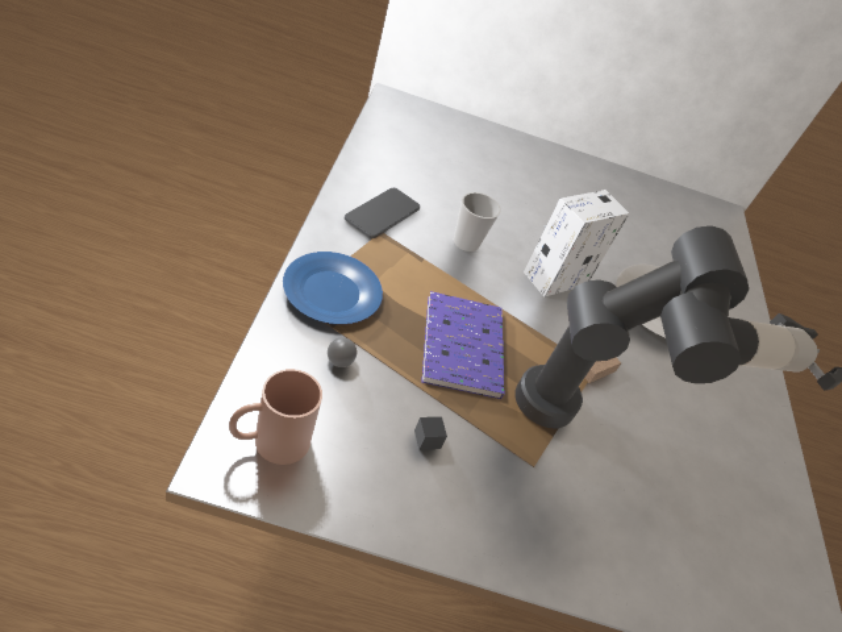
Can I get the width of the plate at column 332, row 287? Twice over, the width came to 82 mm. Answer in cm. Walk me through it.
True size = 8.2 cm (as stated)
There's nothing to calculate: the width is 8.2 cm.
